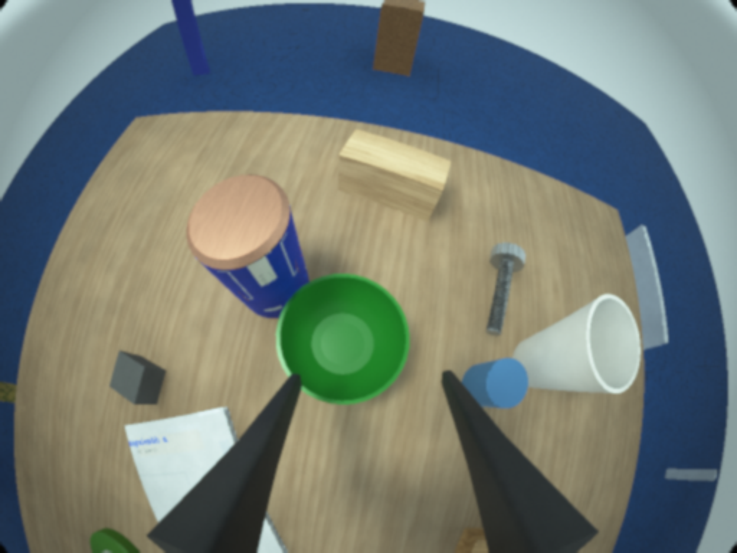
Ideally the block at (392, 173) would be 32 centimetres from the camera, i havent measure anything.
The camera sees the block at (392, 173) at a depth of 25.4 centimetres.
